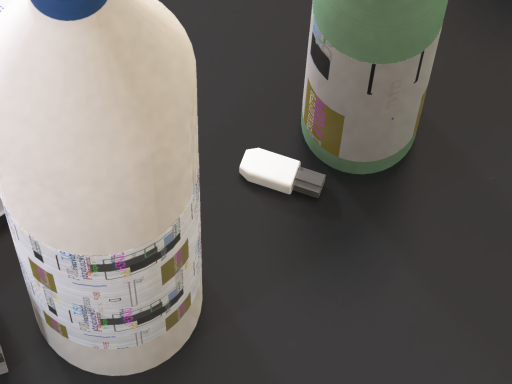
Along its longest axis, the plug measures 4.6 centimetres.
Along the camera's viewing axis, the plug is 84.1 centimetres out.
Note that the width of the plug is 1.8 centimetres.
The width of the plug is 1.8 centimetres.
